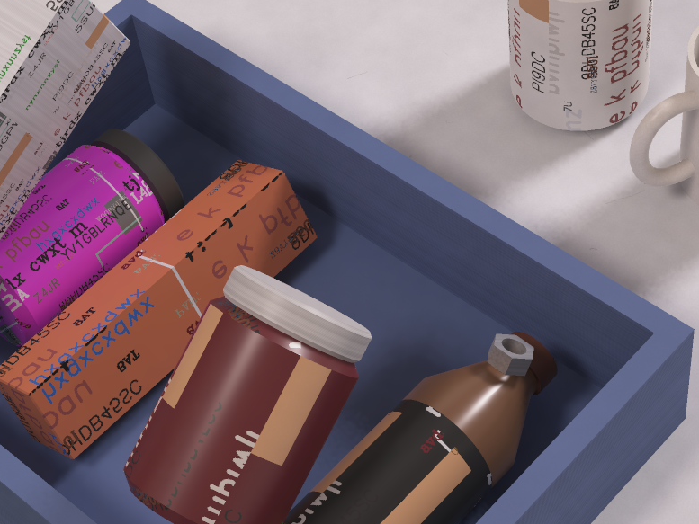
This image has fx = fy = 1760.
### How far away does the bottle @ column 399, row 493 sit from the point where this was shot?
roughly 0.789 m

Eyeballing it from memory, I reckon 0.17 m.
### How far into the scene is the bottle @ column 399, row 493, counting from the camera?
roughly 0.789 m

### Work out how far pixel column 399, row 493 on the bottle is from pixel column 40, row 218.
roughly 0.245 m

